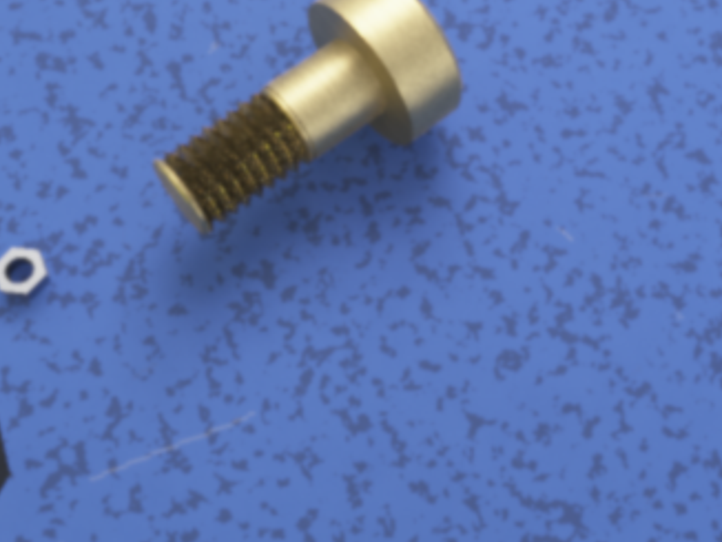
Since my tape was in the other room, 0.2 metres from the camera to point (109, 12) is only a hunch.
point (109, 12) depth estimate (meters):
0.273
